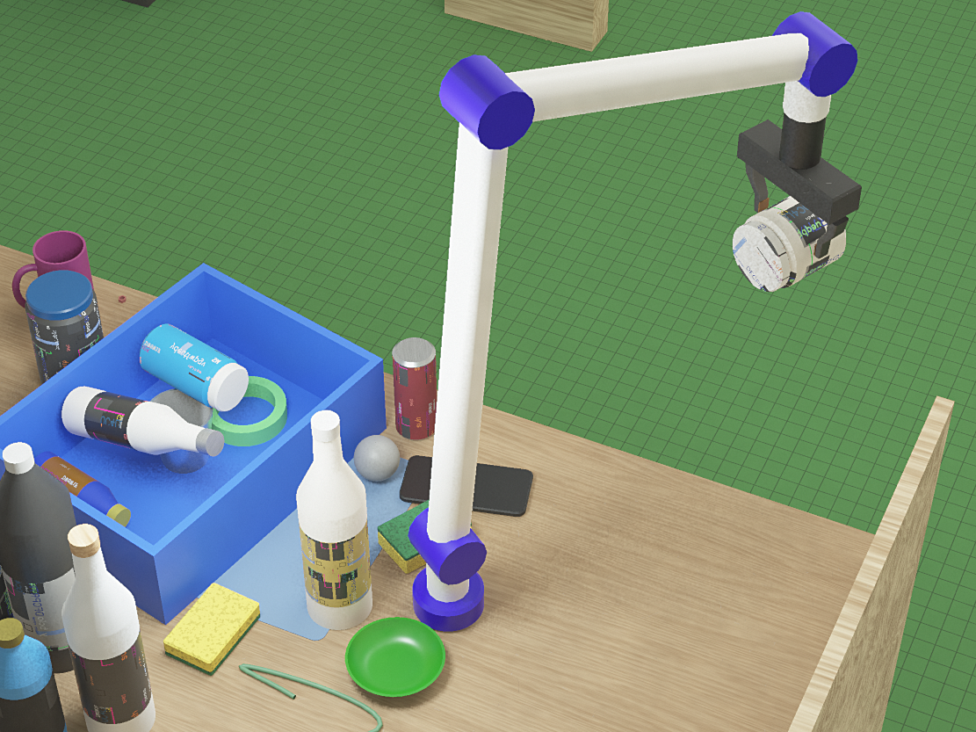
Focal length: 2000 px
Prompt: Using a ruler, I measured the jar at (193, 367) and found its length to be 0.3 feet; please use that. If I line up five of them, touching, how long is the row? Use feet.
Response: 1.5

